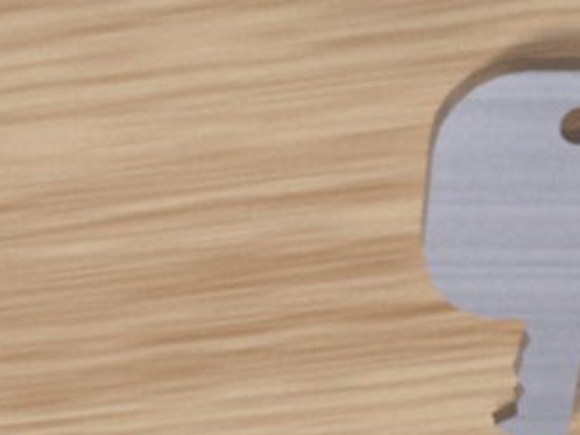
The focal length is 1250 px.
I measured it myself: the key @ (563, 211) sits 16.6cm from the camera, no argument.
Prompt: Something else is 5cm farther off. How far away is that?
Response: 21.6cm.

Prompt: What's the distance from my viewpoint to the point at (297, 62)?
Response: 15.9cm.

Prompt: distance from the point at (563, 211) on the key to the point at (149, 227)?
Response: 5.5cm.

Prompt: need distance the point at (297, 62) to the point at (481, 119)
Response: 2.4cm.

